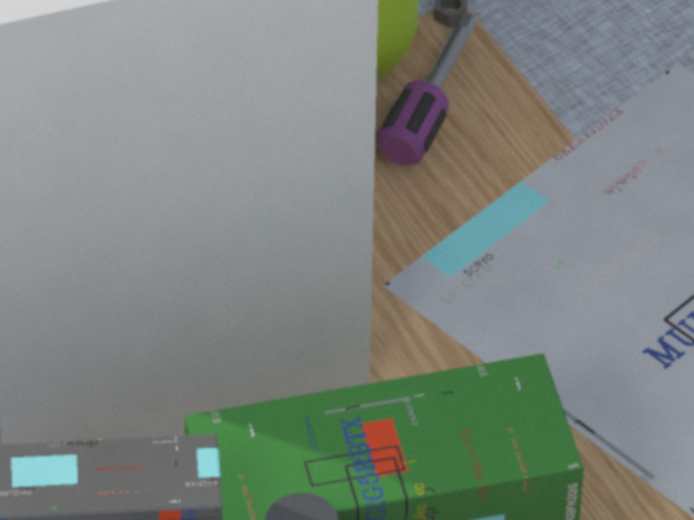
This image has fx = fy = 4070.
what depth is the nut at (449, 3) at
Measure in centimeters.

Roughly 205cm from the viewpoint.

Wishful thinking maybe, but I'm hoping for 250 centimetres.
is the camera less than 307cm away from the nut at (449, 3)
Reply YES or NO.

YES

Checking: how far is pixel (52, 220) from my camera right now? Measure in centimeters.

I'd say 173cm.

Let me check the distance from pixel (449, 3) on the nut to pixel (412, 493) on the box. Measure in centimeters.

It's about 40cm.

